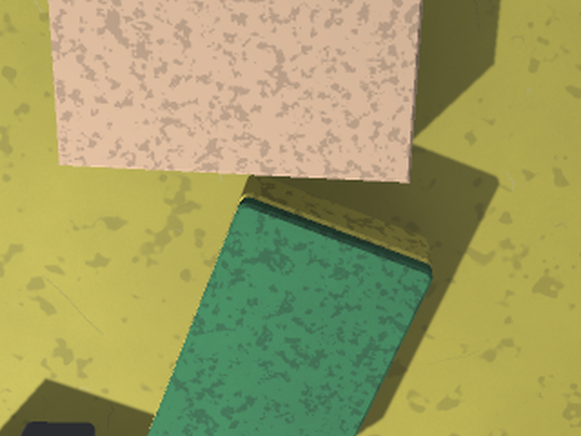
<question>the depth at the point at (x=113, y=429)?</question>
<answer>33.9 centimeters</answer>
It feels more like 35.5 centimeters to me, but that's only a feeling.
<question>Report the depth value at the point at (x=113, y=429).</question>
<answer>33.9 centimeters</answer>
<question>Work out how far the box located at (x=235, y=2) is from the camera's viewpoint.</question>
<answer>24.4 centimeters</answer>
